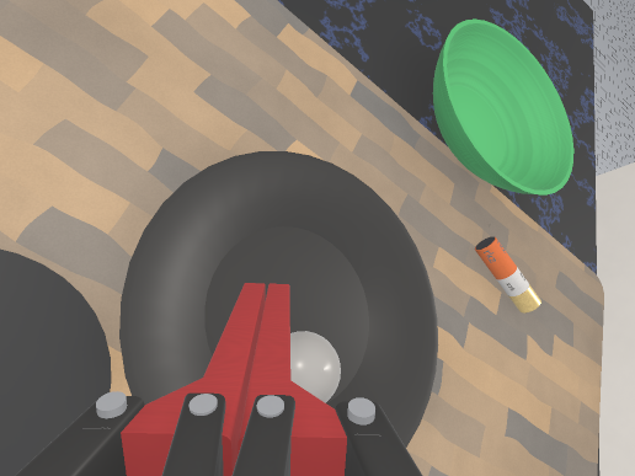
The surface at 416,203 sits 9.7 inches from the camera.
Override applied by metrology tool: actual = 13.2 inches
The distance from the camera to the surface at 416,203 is 13.2 inches.
